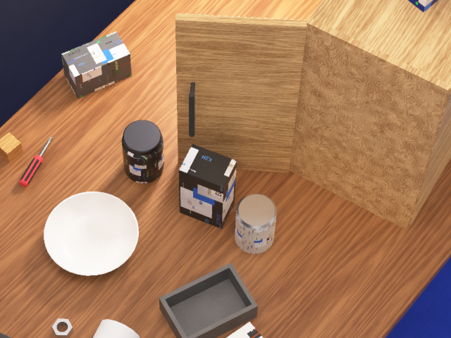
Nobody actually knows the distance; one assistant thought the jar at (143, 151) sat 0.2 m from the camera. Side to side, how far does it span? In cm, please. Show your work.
Depth ≈ 250.5 cm
Endpoints: (123, 152), (163, 150)
Size in the image = √((163 − 123)² + (152 − 150)²) = 40 px
Focal length ≈ 1330 px
True size = depth × size in the image / focal length = 250.5 × 40 / 1330 = 7.5 cm
